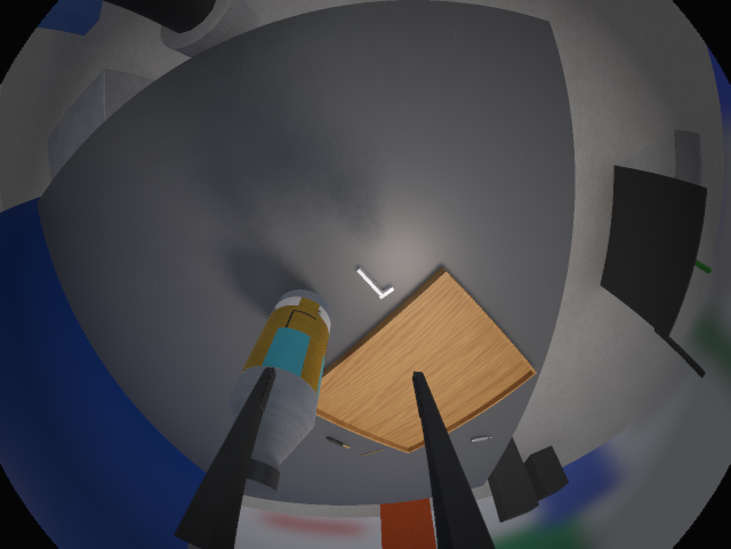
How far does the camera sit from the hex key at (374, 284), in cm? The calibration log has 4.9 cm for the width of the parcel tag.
24.7
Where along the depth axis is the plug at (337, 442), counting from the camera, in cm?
37.2
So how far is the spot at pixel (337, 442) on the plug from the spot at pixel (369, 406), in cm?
12.1
